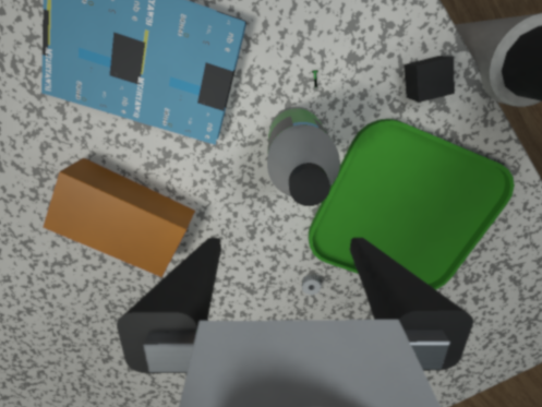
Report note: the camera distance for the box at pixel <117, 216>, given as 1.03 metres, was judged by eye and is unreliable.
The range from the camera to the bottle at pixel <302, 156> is 0.26 metres.
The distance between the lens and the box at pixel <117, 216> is 0.388 metres.
